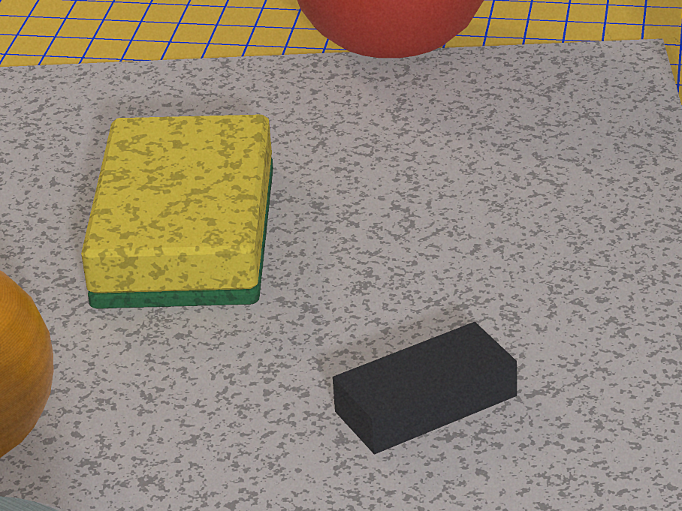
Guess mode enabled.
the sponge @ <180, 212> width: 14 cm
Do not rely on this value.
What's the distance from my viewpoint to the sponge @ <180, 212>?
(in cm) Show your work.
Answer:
Physical span ≈ 6.3 cm
Endpoints: (90, 213), (268, 209)
Span in the image = √((268 - 90)² + (213 - 209)²) = 178 px
Focal length ≈ 2060 px
Distance from the camera = focal length × physical span / span in the image = 2060 × 6.3 / 178 = 72.9 cm
